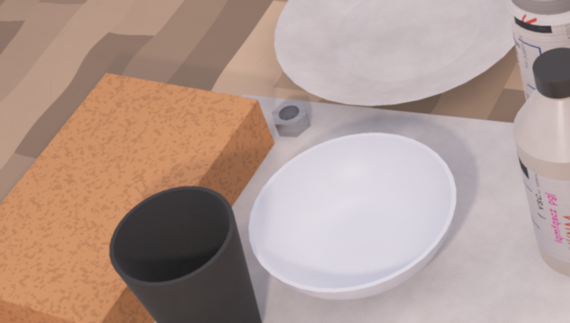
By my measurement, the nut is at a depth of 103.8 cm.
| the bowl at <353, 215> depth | 94.5 cm. |
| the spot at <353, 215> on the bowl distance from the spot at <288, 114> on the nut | 12.8 cm. |
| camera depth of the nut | 103.8 cm. |
